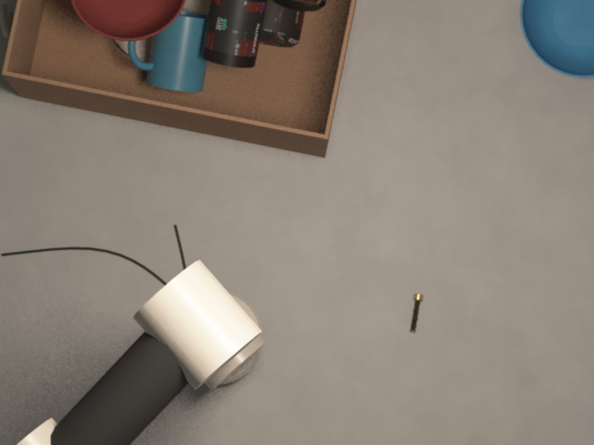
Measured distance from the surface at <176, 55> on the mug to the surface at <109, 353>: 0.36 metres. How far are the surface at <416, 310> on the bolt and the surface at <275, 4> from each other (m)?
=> 0.39 metres
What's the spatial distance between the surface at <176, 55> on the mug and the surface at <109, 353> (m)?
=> 0.36 metres, as you mentioned.
